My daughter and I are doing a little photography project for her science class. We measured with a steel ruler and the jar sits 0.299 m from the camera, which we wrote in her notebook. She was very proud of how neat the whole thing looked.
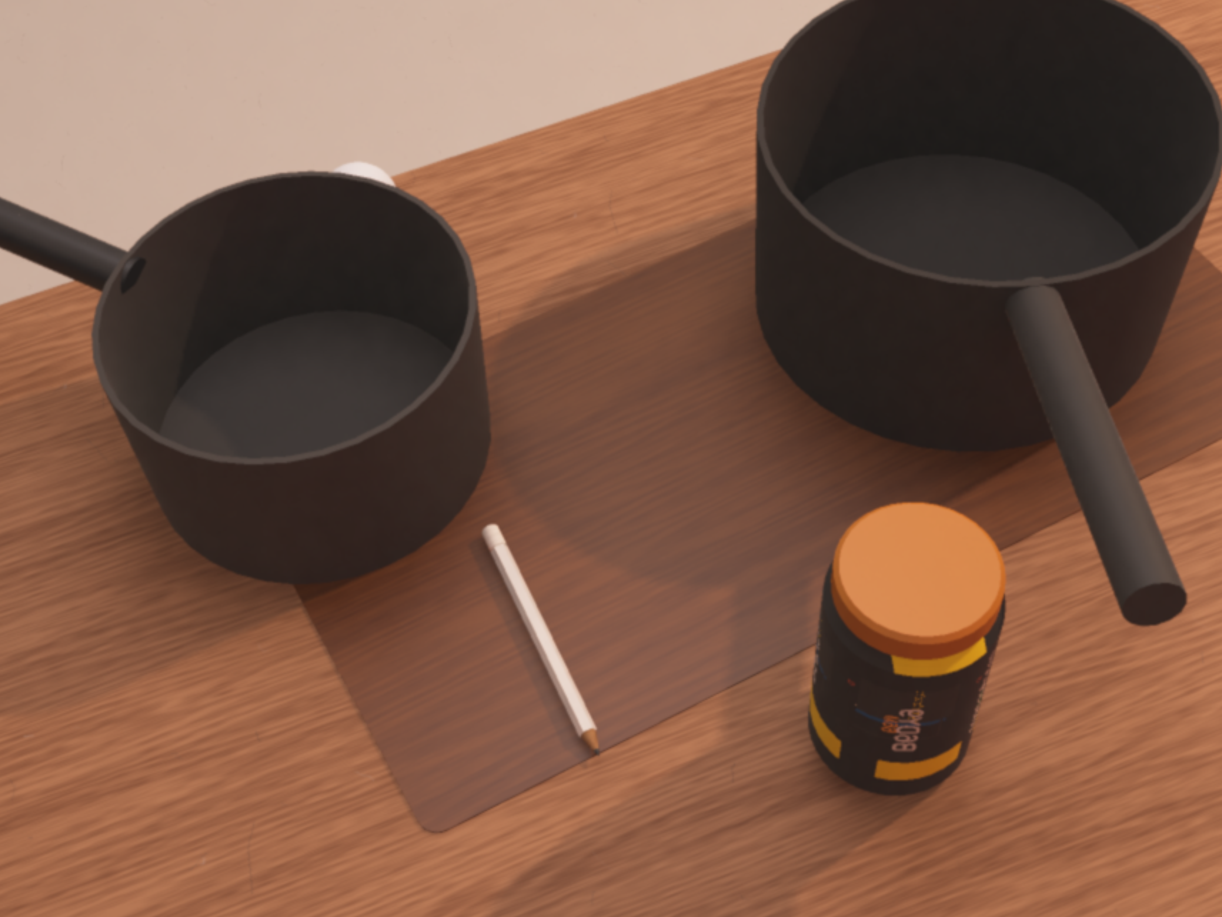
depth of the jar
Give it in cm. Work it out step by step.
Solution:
Depth ≈ 29.9 cm, as given
Answer: 29.9 cm
